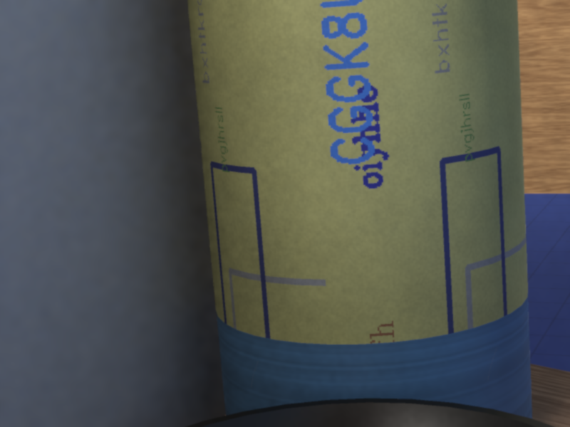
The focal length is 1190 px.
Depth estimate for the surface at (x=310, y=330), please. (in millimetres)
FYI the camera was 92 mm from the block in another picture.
298
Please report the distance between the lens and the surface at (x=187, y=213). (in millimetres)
339
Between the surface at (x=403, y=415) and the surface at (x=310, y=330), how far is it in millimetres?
32
